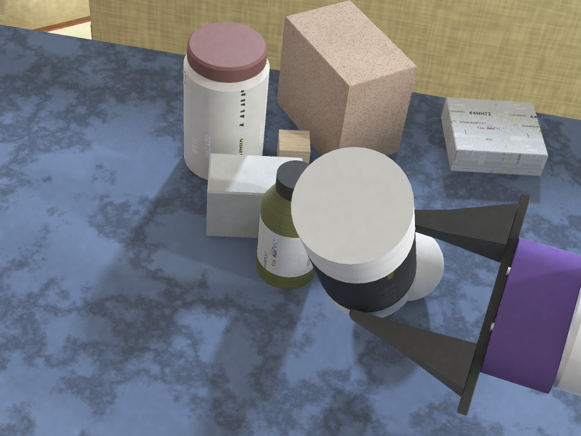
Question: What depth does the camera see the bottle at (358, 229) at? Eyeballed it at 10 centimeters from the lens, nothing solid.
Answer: about 43 centimeters

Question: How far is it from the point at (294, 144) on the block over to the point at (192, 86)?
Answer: about 11 centimeters

